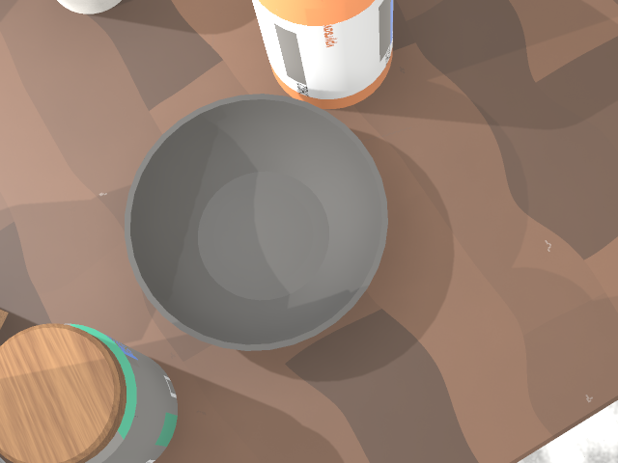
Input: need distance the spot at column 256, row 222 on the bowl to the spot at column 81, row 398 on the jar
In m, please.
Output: 0.158
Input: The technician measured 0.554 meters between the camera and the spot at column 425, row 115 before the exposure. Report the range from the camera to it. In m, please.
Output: 0.554
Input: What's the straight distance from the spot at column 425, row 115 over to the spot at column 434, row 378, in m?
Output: 0.14
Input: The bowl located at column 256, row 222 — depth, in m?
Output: 0.543
